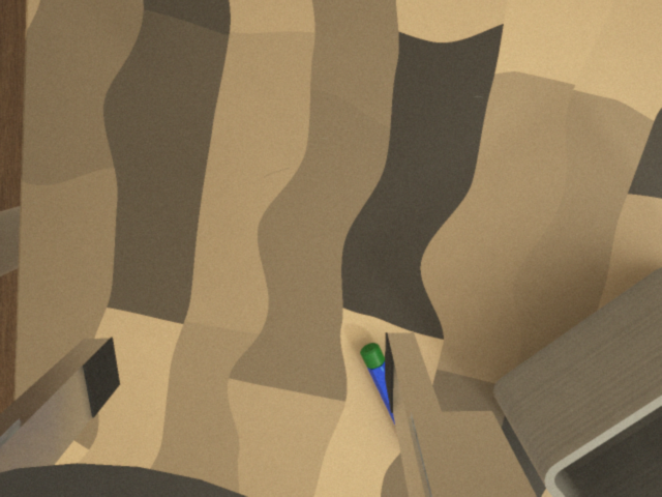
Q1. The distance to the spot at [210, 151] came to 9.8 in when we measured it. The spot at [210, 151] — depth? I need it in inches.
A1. 9.8 in

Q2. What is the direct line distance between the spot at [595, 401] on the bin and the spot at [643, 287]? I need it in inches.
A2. Approx. 3 in

